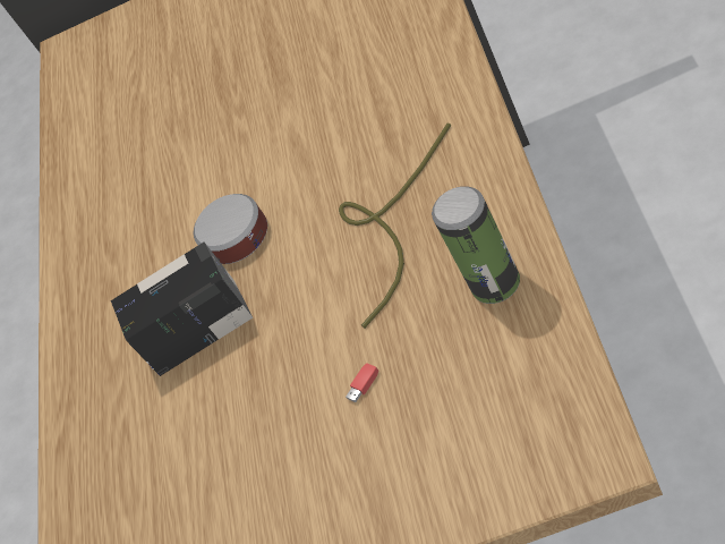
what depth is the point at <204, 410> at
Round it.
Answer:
130 centimeters
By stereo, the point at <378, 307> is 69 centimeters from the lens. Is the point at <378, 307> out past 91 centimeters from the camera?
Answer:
no
